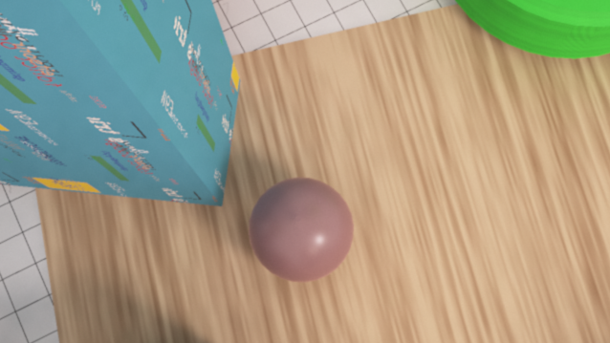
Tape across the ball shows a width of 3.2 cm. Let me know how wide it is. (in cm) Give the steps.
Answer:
Real span ≈ 3.2 cm (as stated)
Answer: 3.2 cm
